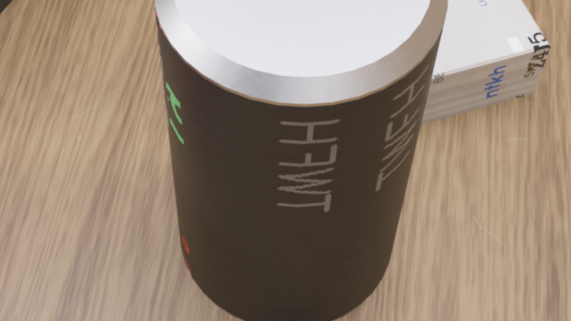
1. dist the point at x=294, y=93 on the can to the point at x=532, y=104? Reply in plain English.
That's roughly 17 cm.
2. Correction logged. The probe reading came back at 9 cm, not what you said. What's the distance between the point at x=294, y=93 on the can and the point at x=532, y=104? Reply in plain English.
I get 9 cm.
